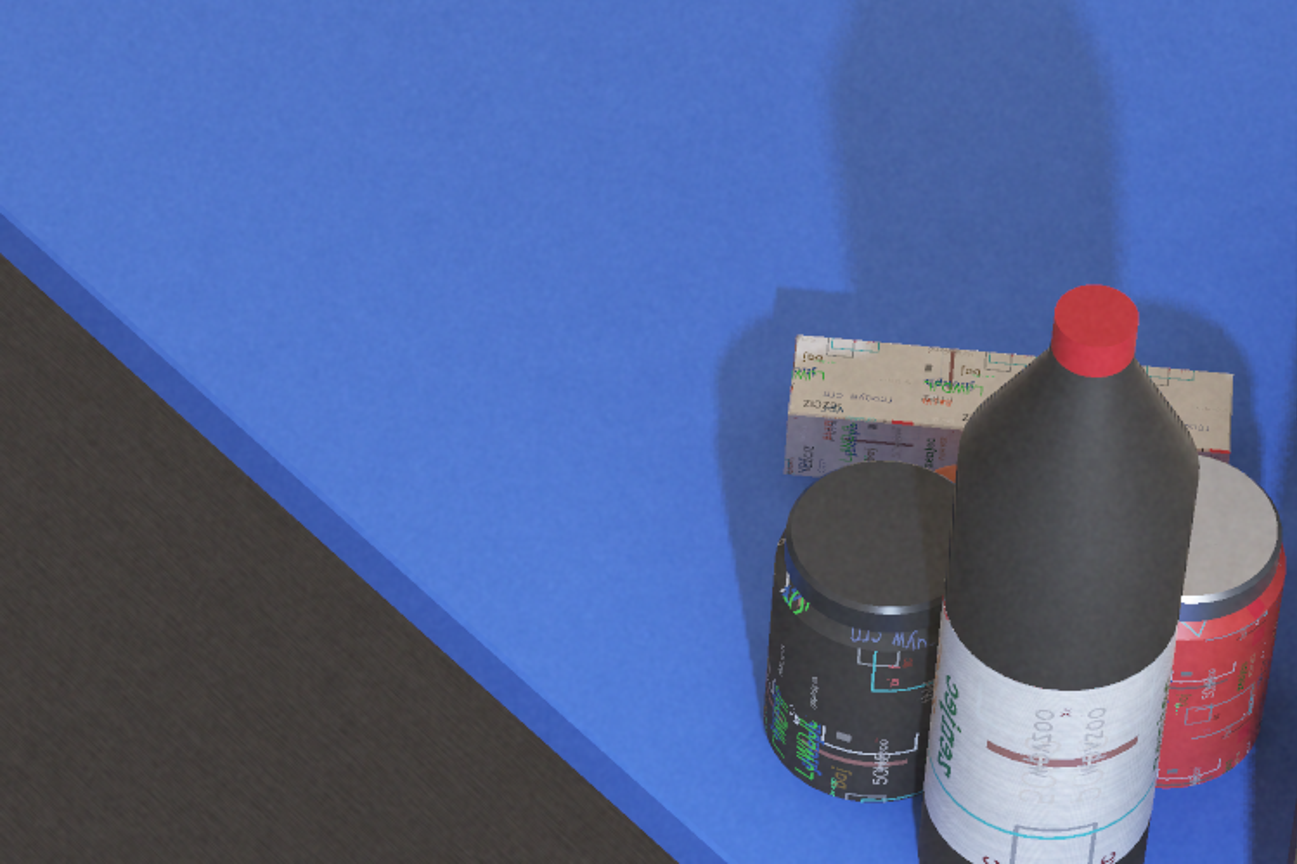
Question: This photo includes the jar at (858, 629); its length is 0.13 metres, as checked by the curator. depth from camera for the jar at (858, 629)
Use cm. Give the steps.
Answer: True size = 13.0 cm (from the question)
Edges: (836, 795), (871, 461)
Apparent size = sqrt((871 - 836)^2 + (795 - 461)^2) = 336 px
Focal length: about 6660 px
Distance = focal length * true size / apparent size = 6660 * 13.0 / 336 = 257.7 cm
